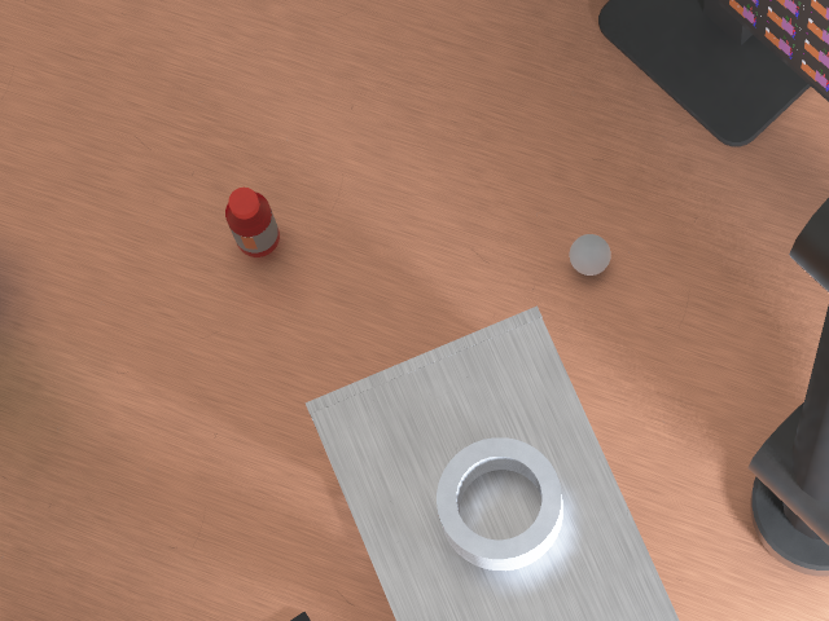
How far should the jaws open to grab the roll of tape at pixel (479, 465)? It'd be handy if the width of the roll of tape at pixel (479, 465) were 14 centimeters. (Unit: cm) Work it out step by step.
Depth ≈ 227.1 cm
Edges: (437, 503), (562, 503)
Apparent size = 562 - 437 = 125 px
Focal length ≈ 2570 px
True size = depth * apparent size / focal length = 227.1 * 125 / 2570 = 11.0 cm
